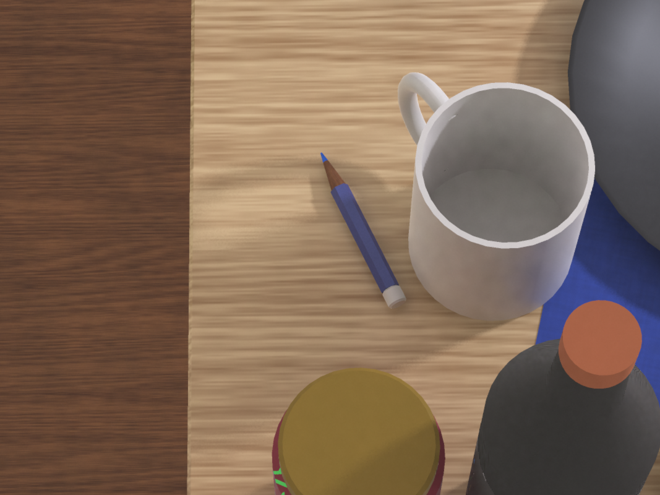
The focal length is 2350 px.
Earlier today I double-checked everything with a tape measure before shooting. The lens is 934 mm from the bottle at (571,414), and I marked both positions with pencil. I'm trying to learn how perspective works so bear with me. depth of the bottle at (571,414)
934 mm
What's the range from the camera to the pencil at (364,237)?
1214 mm
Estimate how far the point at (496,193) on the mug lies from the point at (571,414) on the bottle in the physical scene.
309 mm
